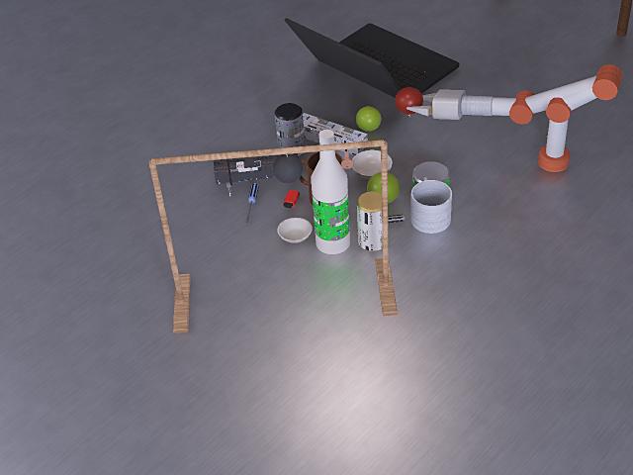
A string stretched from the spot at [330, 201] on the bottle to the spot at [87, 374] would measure 2 feet.
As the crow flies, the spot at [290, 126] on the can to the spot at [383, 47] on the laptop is 1.7 feet.
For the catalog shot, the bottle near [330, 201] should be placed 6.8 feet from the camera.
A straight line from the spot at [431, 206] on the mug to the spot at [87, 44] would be 4 feet long.
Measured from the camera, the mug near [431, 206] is 7.3 feet away.
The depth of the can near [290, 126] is 8 feet.
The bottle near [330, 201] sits 7 feet from the camera.
